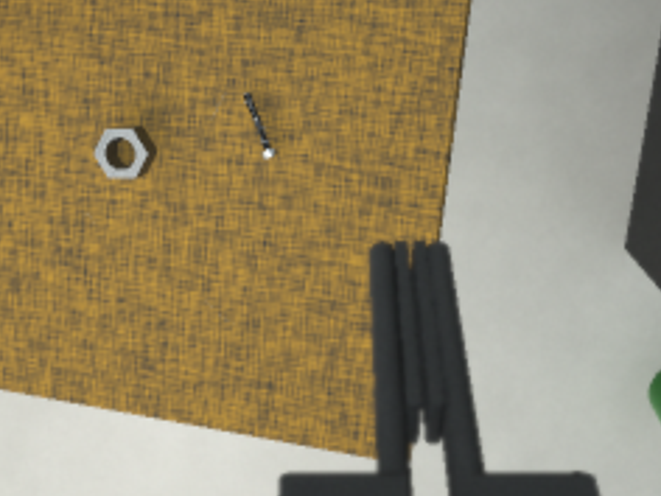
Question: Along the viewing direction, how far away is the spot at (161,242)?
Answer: Looks like 40.1 cm.

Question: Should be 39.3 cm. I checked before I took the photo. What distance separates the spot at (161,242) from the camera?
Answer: Depth: 39.3 cm.

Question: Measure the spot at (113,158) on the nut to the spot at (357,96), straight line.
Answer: Straight line: 13 cm.

